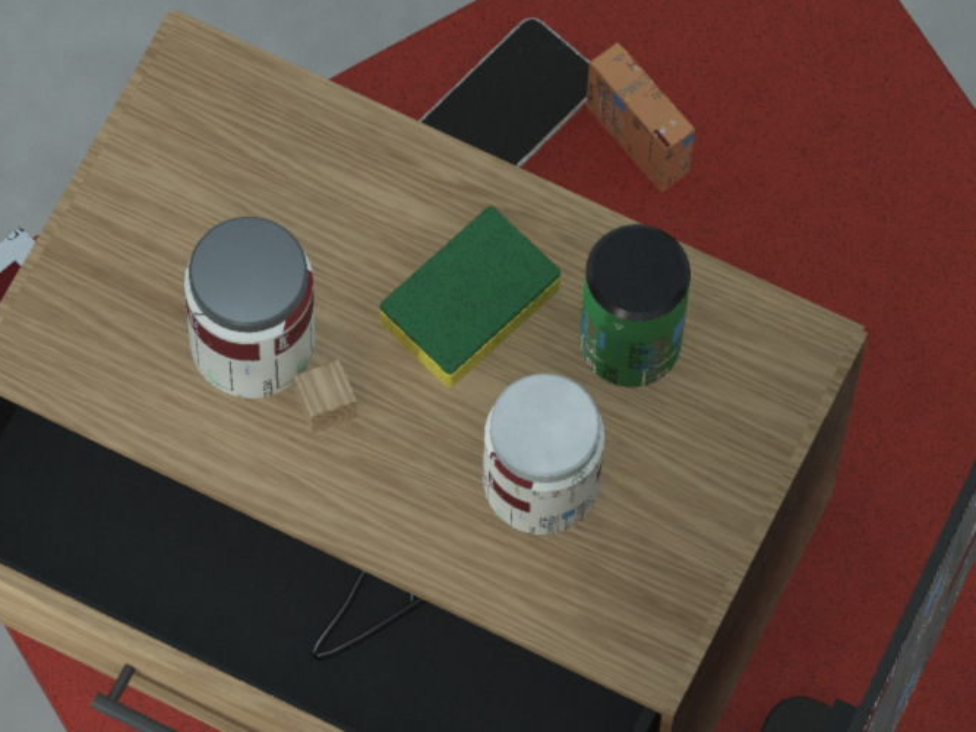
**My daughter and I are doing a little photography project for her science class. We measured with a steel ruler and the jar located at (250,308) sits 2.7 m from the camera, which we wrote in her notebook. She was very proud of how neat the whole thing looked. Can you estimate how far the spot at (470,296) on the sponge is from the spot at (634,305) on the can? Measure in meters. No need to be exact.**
Straight line: 0.1 m.

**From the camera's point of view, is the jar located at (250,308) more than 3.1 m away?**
no

